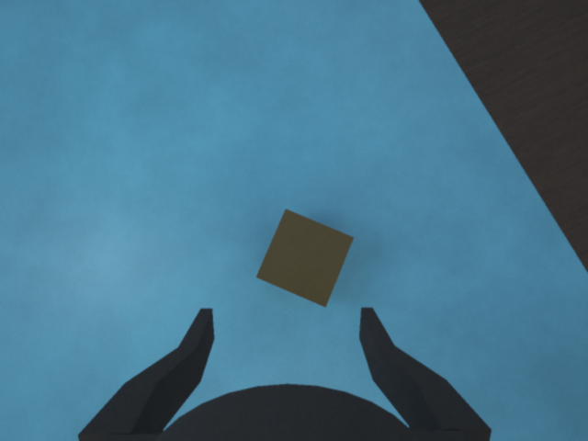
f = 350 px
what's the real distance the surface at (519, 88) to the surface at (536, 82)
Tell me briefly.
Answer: ~64 millimetres
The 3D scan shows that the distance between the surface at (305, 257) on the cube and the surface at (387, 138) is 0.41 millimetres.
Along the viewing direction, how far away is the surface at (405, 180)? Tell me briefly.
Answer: It's about 246 millimetres away.
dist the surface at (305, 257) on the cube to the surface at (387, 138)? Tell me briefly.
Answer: That 0.41 millimetres doesn't fit this picture. I'd estimate 112 millimetres.
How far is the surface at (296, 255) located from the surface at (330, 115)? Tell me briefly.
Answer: I get 112 millimetres.
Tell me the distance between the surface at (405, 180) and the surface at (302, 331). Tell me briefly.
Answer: Straight line: 124 millimetres.
